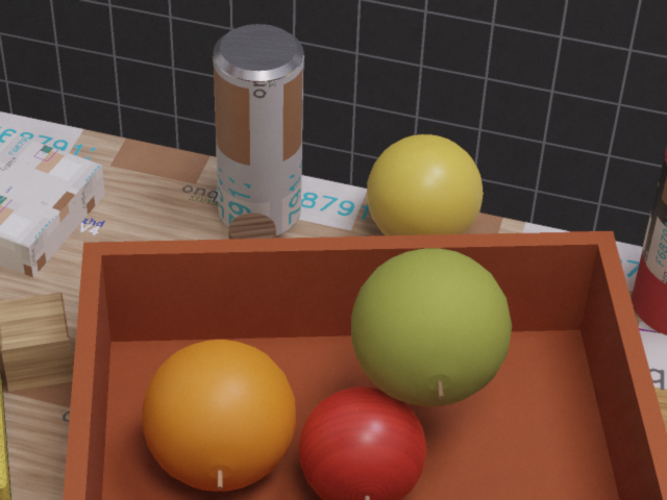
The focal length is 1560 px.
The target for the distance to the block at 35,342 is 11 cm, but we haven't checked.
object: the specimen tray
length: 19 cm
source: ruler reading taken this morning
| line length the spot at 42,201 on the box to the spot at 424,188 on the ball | 24 cm. |
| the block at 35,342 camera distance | 87 cm. |
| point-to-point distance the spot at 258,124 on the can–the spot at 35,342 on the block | 18 cm. |
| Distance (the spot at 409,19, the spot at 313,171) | 21 cm. |
